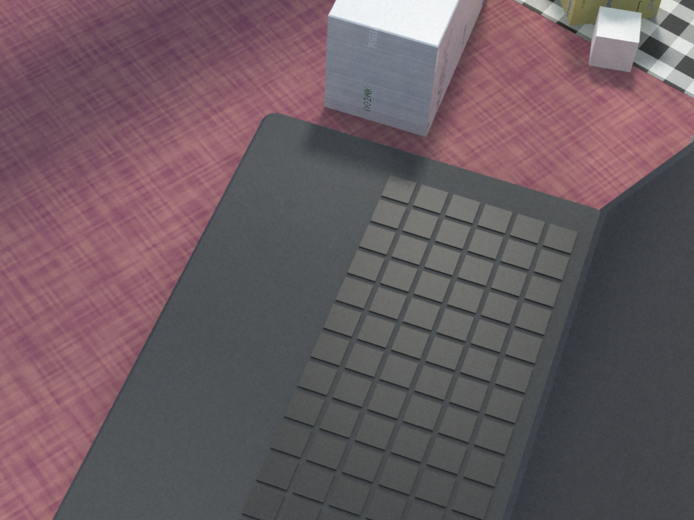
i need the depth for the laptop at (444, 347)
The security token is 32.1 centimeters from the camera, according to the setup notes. It's roughly 74.5 centimeters from the lens.
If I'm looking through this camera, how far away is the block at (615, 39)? That's 86.2 centimeters.
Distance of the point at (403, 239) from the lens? Estimated at 78.5 centimeters.
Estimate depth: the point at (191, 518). Depth: 68.4 centimeters.
